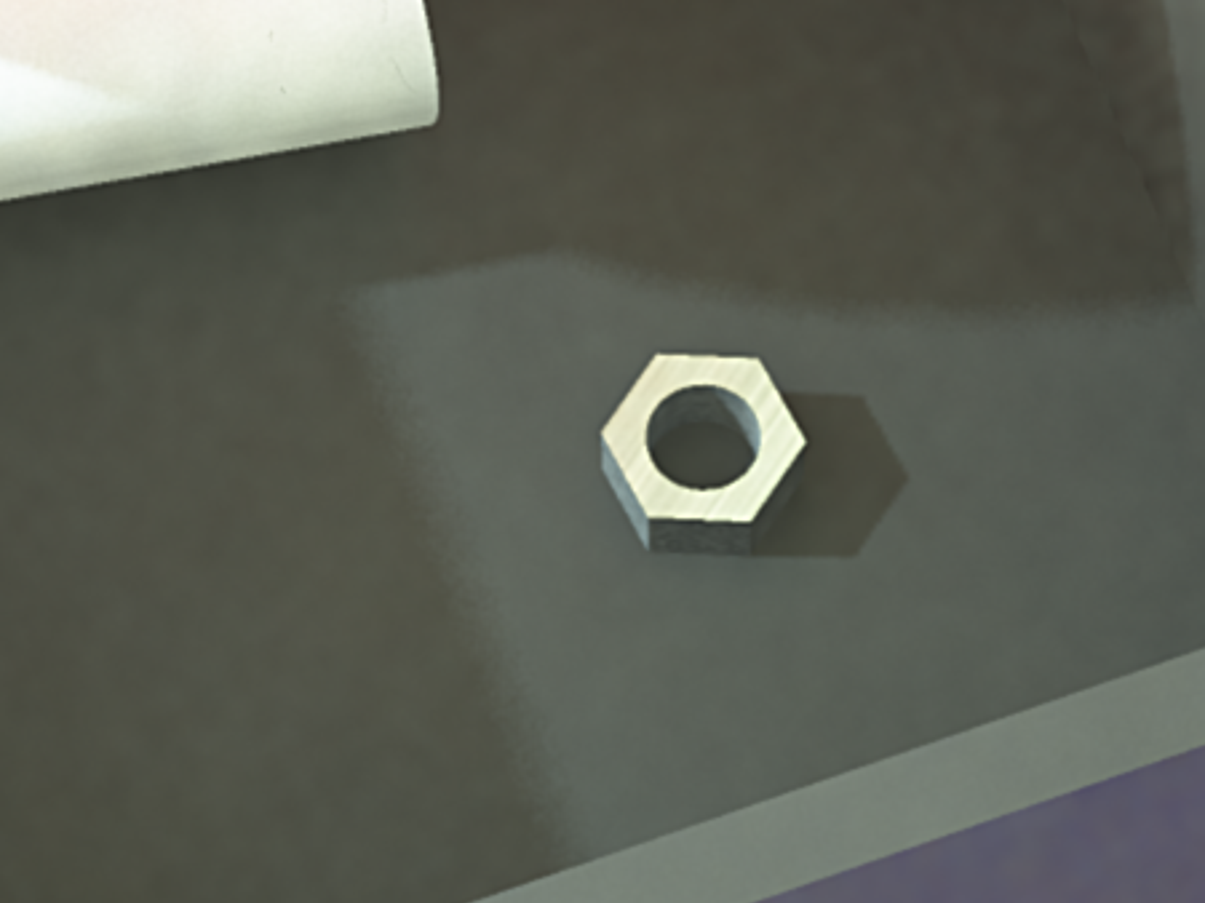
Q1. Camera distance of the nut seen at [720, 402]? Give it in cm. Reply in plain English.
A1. Relative to the camera, the nut seen at [720, 402] sits at a depth of 94.2 centimetres.

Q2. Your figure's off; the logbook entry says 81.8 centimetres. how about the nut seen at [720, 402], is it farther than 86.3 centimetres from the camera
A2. No.

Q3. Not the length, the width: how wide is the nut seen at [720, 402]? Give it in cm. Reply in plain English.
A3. The true width of the nut seen at [720, 402] is 2.5 centimetres.

